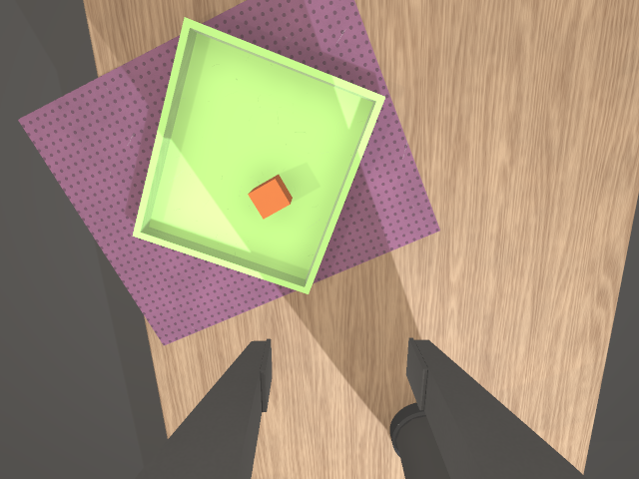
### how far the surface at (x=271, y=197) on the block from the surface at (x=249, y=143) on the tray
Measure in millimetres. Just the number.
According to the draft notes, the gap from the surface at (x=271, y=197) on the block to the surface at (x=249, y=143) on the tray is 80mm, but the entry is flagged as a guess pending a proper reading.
70

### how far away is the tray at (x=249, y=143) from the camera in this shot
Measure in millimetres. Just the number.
427

